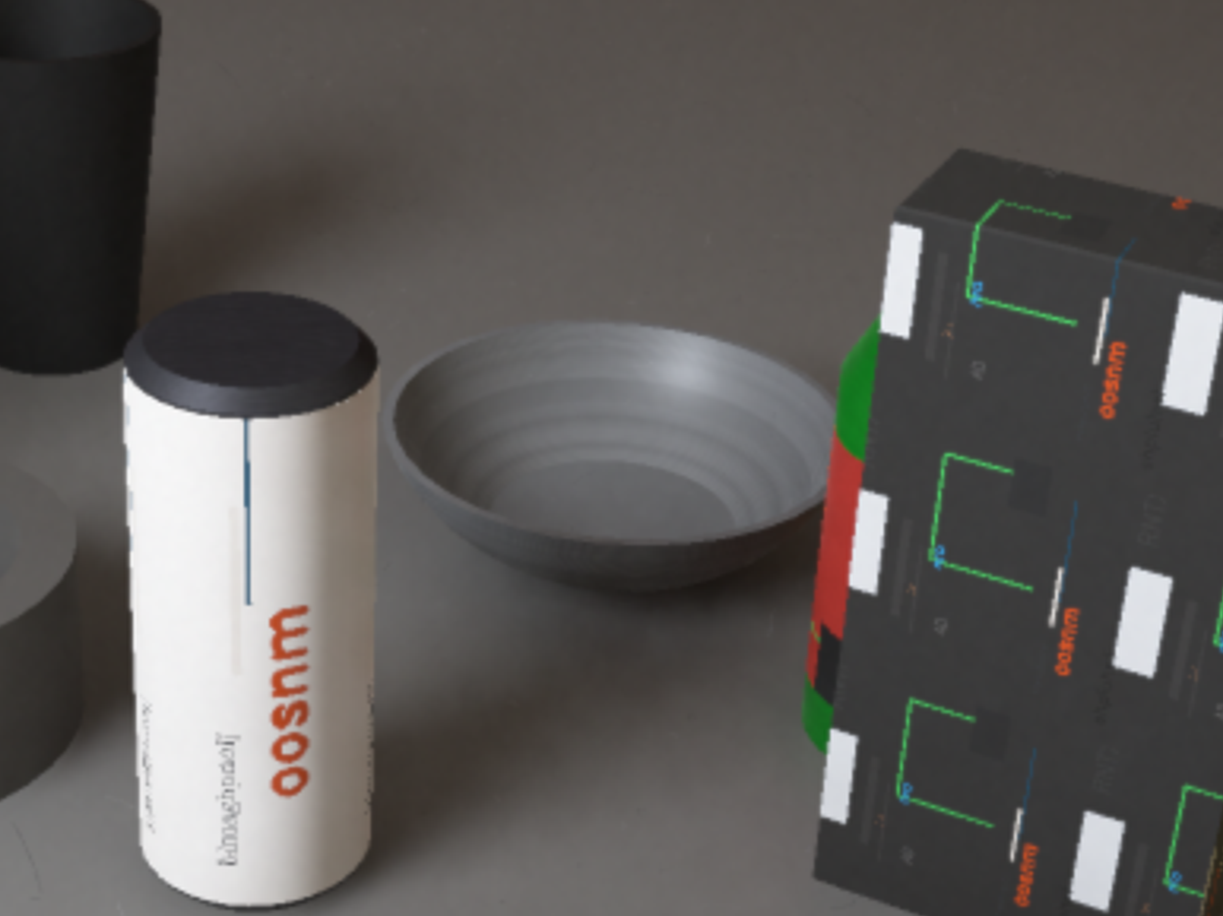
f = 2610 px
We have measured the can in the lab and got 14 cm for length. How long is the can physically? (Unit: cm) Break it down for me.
Real size ≈ 14.0 cm (from the question)
No estimate is needed, so the answer is 14.0 cm.
